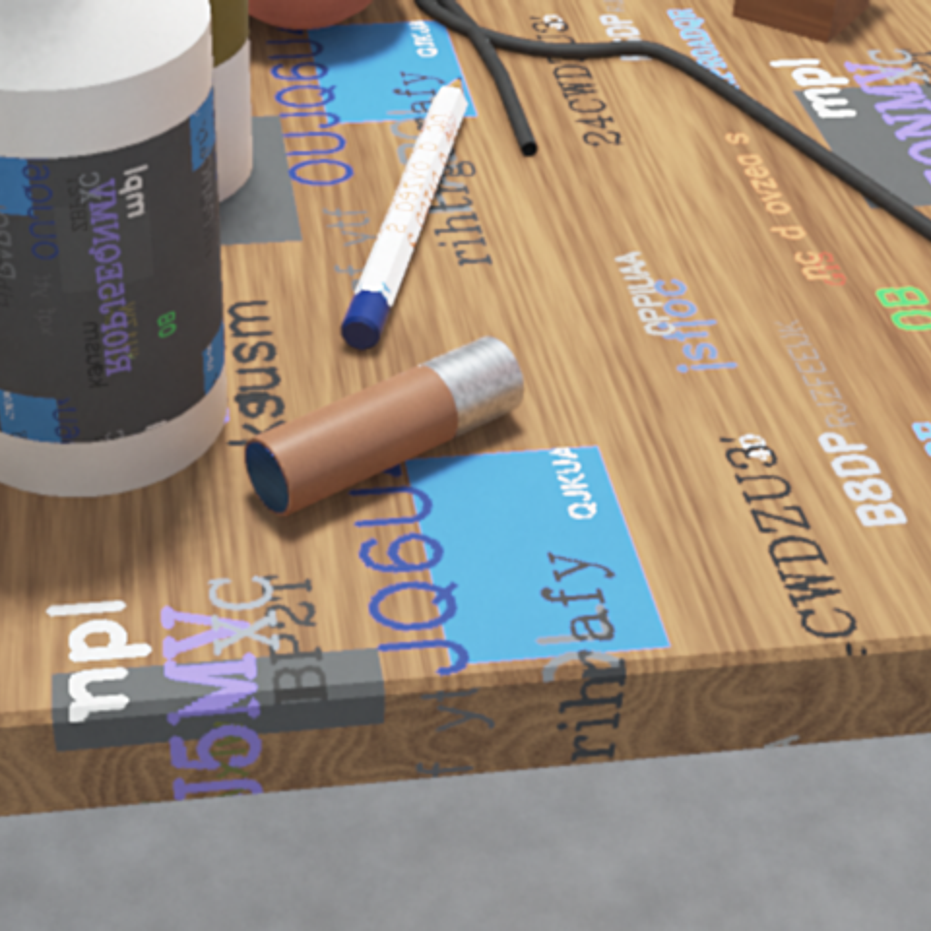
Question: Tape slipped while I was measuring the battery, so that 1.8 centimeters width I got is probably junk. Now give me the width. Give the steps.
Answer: Depth ≈ 38.5 cm
Edges: (368, 387), (401, 461)
Size in the image = √((401 - 368)² + (461 - 387)²) = 81 px
Focal length ≈ 1760 px
True size = depth × size in the image / focal length = 38.5 × 81 / 1760 = 1.8 cm
